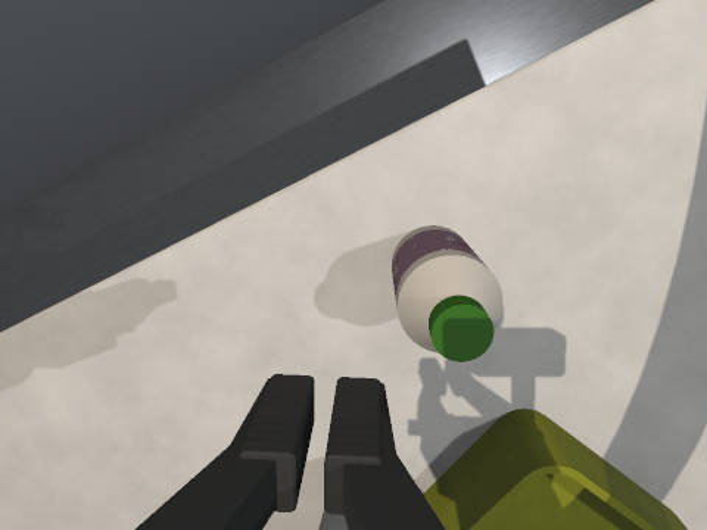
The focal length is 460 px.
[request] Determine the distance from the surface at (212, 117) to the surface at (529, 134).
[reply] 1057 mm
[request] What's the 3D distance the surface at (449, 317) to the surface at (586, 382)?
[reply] 207 mm
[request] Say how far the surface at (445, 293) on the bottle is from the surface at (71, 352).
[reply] 305 mm
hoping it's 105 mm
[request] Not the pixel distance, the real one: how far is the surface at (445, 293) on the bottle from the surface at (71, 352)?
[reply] 305 mm
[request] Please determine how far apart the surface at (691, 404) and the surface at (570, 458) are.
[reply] 127 mm
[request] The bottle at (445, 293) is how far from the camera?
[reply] 235 mm
